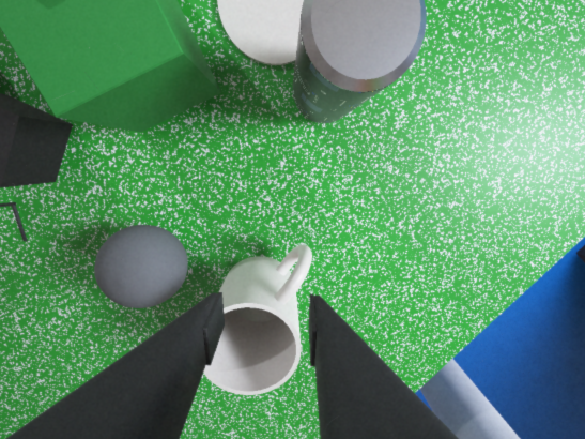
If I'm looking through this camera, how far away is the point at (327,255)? Seen from the camera, the point at (327,255) lies at a depth of 28.5 centimeters.
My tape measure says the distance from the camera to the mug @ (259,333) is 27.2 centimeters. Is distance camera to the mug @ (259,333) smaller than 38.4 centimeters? Yes
